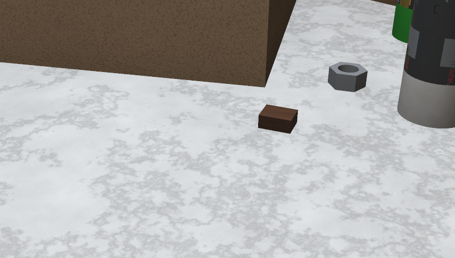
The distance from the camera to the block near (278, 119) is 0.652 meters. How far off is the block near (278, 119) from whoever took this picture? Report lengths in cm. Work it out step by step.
Distance from the camera: about 65.2 cm, as given
So the depth is 65.2 cm.
